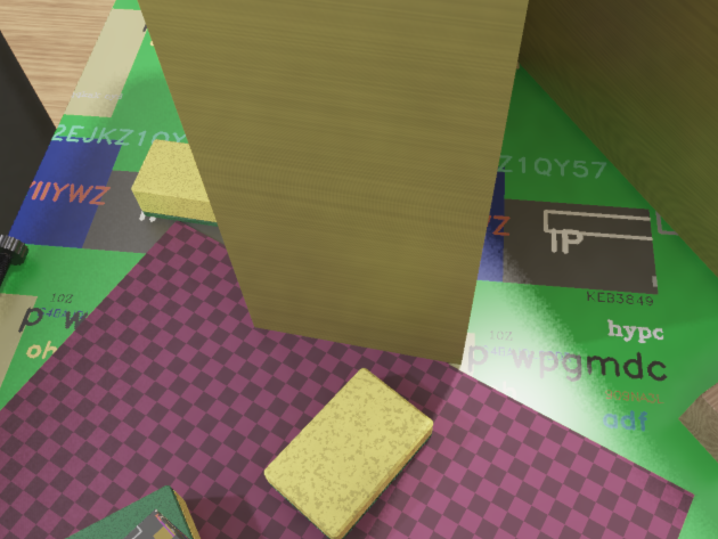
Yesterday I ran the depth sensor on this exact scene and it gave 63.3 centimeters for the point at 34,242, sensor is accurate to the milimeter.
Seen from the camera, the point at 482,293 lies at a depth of 58.6 centimeters.
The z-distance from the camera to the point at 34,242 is 63.3 centimeters.
